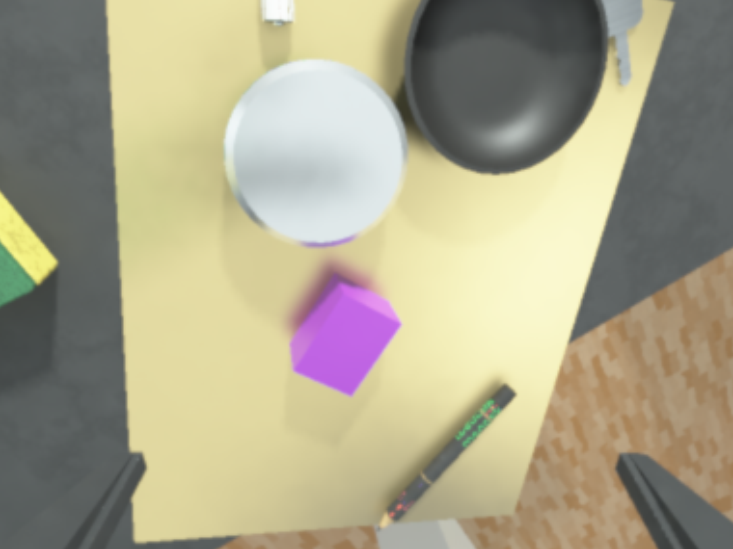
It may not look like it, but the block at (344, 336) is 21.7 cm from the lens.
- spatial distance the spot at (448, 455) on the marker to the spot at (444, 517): 5.7 cm.
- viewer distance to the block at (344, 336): 21.7 cm.
